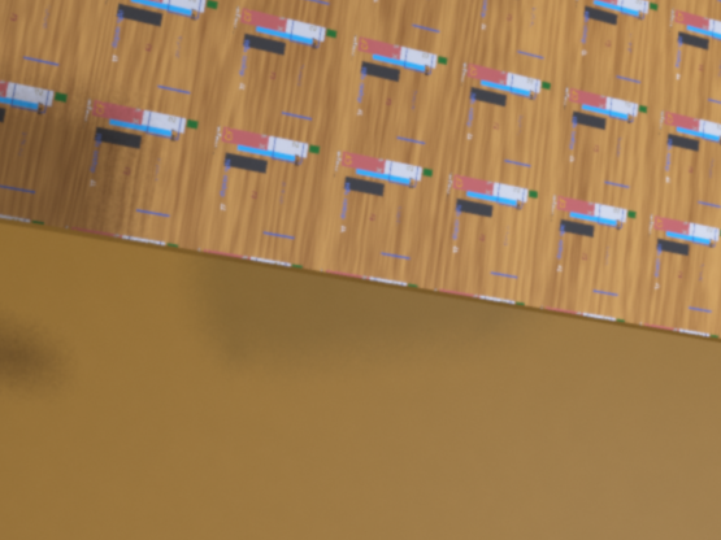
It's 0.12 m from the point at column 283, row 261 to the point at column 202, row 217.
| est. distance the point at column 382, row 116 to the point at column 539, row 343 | 0.85 m. |
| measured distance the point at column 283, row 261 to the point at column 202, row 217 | 0.12 m. |
